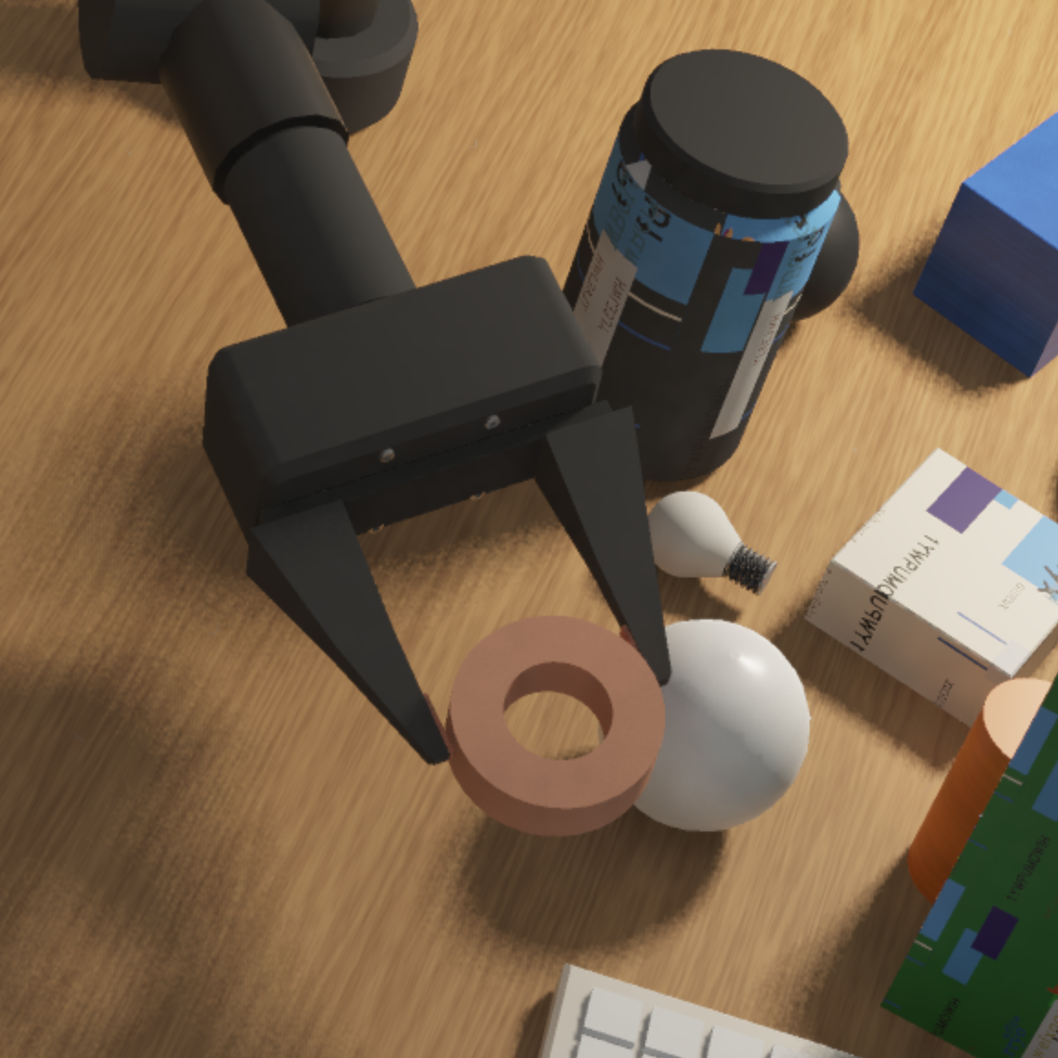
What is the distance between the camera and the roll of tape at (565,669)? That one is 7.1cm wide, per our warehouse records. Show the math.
Real size = 7.1 cm, as given
Edge pixels: (450, 705), (658, 747)
Size in pixels = √((658 - 450)² + (747 - 705)²) = 212 px
Focal length ≈ 3770 px
Distance from the camera = focal length · real size / size in pixels = 3770 · 7.1 / 212 = 126.3 cm
